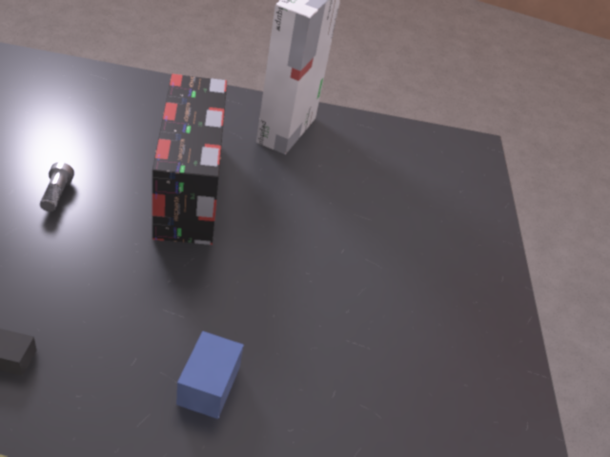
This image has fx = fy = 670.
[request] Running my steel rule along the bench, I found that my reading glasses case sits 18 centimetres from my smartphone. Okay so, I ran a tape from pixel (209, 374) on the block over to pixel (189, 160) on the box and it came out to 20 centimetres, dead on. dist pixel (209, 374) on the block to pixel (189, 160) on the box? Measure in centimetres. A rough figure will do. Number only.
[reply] 20
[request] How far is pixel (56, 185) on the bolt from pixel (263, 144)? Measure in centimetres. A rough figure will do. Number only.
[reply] 24
